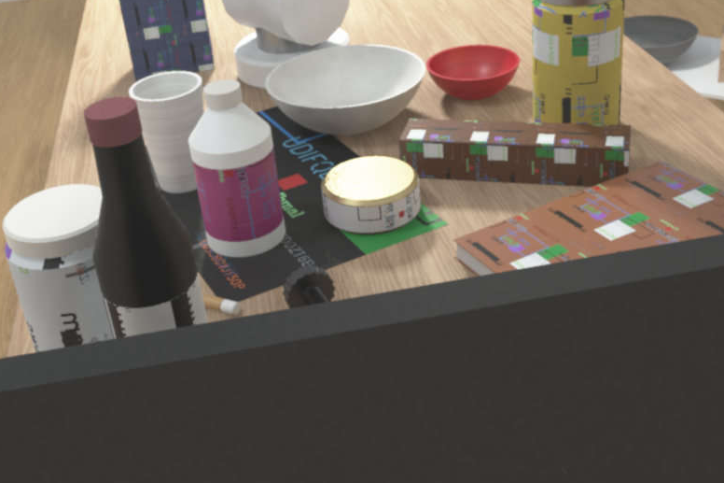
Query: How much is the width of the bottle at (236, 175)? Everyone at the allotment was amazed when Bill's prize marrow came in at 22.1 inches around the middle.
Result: Width-wise, the bottle at (236, 175) comes in at 2.6 inches.
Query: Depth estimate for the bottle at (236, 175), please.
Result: The distance from the camera to the bottle at (236, 175) is 31.1 inches.
